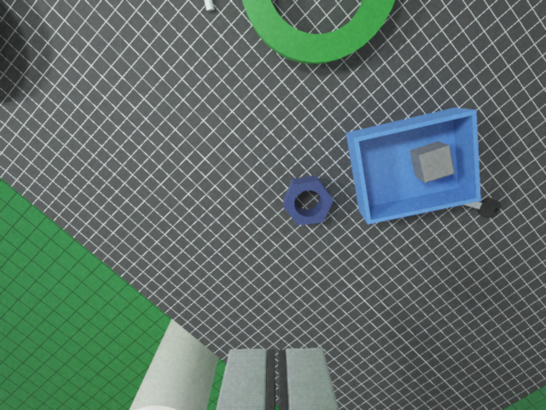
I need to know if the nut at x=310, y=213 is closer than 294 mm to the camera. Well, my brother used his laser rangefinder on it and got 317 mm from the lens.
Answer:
No.
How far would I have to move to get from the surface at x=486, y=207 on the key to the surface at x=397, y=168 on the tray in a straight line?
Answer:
94 mm.
